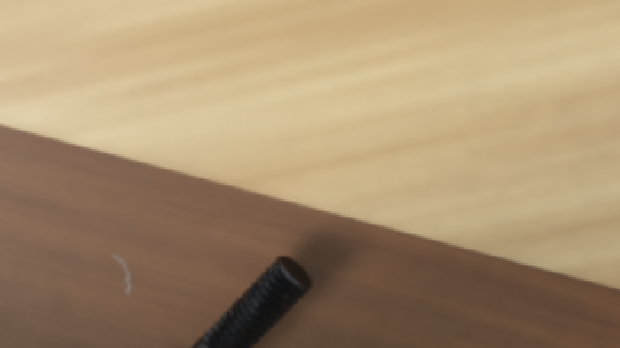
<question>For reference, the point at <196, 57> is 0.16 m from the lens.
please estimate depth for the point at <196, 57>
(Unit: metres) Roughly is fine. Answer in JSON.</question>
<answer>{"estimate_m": 0.16}</answer>
